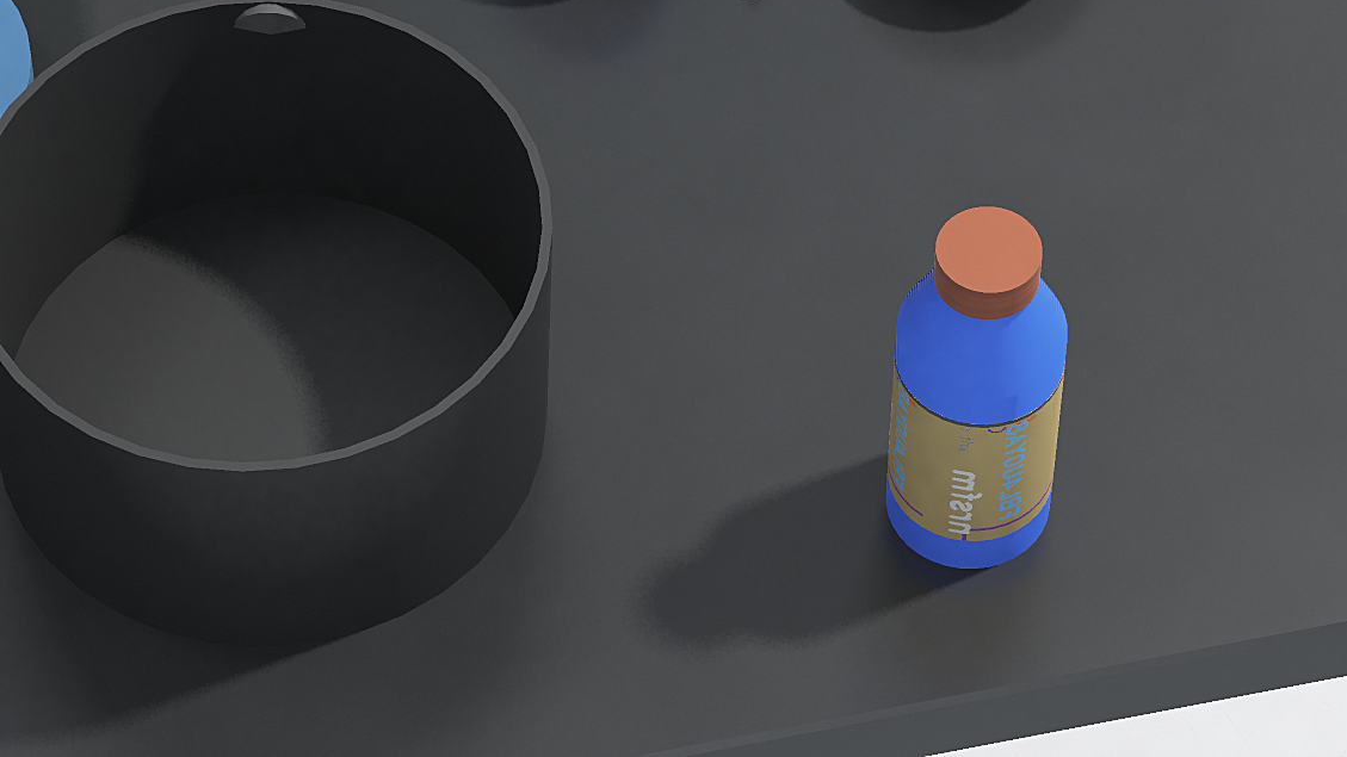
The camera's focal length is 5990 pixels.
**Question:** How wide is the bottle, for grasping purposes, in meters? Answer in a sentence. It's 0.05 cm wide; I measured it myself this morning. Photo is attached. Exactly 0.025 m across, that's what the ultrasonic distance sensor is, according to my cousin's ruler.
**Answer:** About 0.05 m, going by the photo. Is 0.05 cm a typo?

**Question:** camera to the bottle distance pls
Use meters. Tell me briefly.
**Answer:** Depth: 1.69 m.

